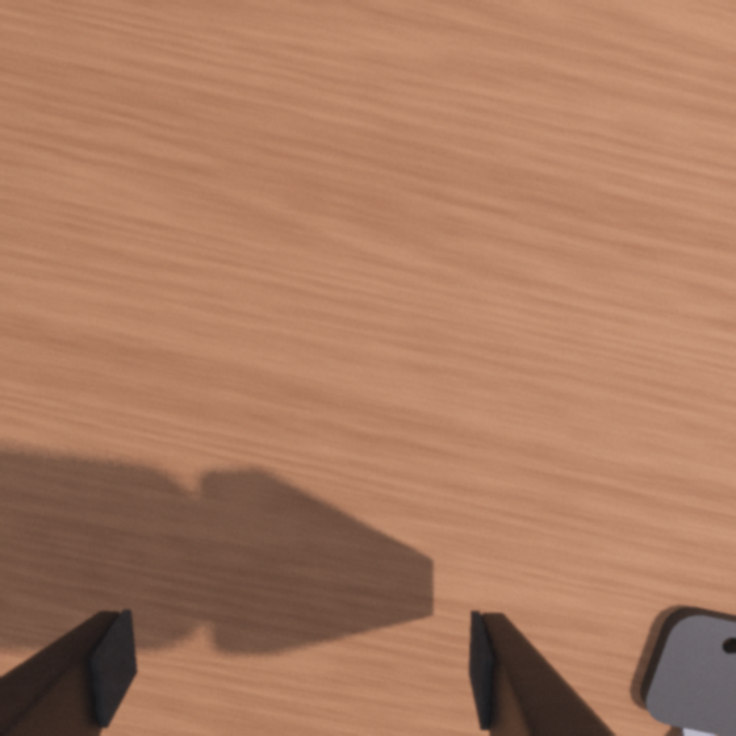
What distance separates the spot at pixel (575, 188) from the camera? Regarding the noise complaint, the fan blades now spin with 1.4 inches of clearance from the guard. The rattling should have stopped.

4.5 inches.

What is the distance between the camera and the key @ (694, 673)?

5.2 inches.

